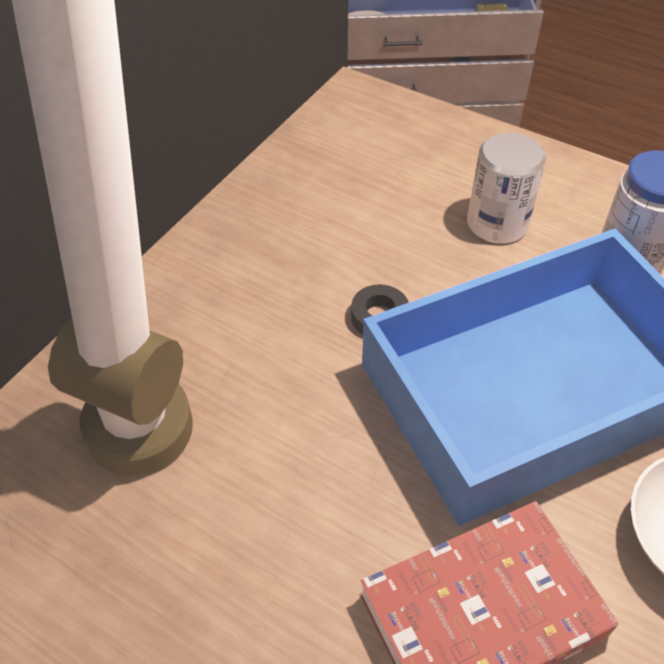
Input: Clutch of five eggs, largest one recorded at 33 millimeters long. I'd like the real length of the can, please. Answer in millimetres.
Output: About 126 millimeters
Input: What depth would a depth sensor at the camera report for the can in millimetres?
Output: About 874 millimeters
